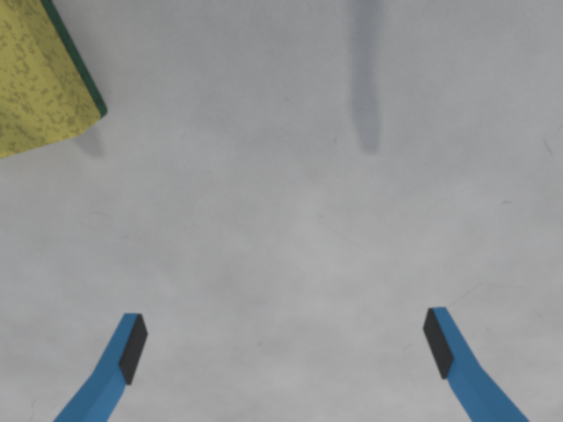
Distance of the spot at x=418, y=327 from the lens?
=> 20.6 cm
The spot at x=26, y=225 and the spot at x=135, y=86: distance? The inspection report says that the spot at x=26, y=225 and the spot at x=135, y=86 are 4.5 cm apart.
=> 4.5 cm
